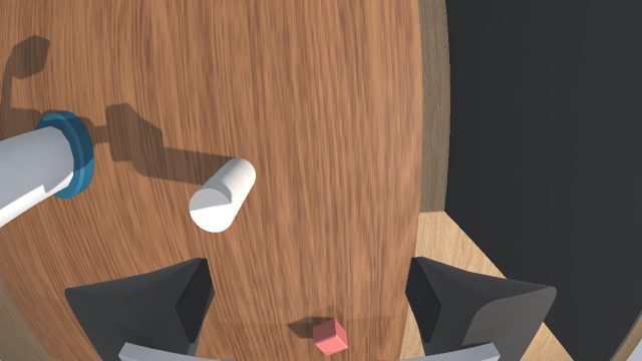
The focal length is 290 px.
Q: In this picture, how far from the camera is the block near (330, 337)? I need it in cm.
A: roughly 26.5 cm
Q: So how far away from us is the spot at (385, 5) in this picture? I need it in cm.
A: roughly 19.6 cm
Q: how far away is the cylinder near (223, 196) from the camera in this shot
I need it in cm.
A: roughly 16.3 cm
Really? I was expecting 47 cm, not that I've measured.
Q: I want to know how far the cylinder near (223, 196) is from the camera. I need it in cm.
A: roughly 16.3 cm
